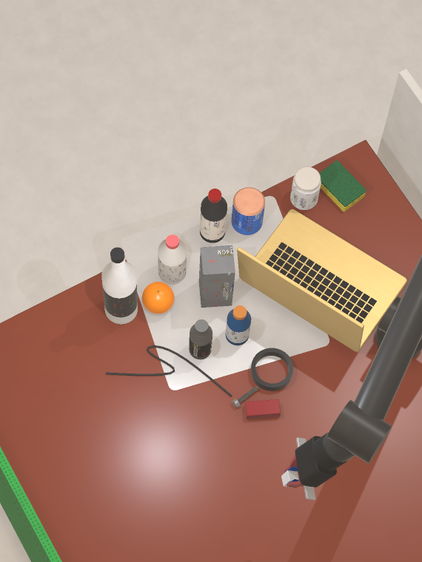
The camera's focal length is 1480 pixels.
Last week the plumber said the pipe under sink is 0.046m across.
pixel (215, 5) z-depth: 4.9m.
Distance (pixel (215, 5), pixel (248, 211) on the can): 1.6m.
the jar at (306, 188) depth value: 3.4m.
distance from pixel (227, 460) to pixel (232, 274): 0.4m.
